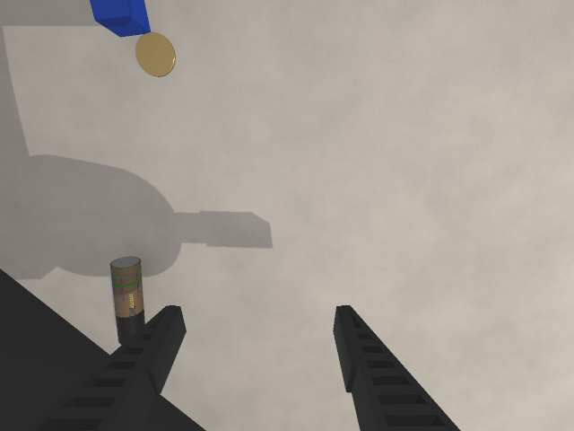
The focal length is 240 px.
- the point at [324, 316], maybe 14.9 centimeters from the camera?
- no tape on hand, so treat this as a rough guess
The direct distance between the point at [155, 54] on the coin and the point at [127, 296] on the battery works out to 16.1 centimeters.
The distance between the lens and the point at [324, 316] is 19.1 centimeters.
